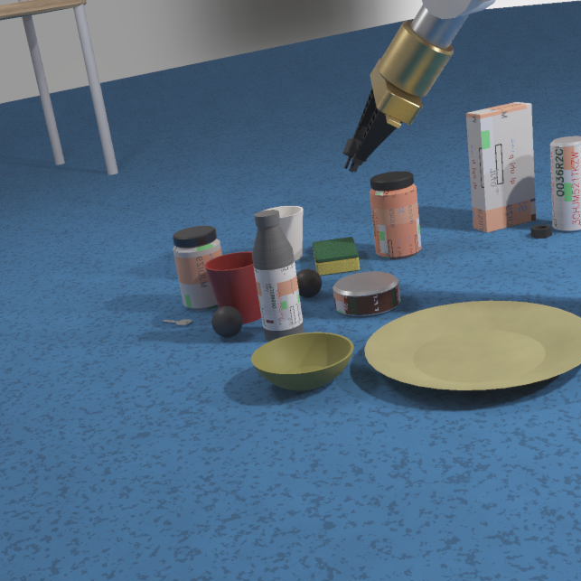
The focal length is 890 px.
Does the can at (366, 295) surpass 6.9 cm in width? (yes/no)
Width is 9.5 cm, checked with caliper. Yes
